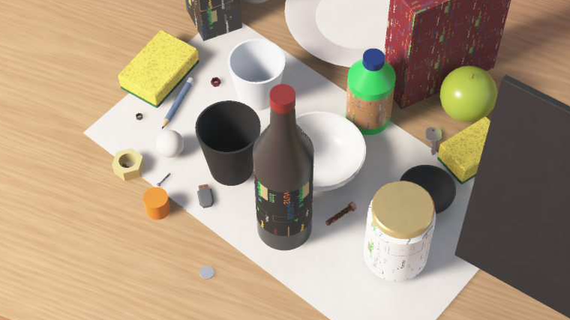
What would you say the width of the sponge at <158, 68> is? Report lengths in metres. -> 0.08 m
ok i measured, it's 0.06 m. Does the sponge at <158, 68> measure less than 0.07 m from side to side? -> yes
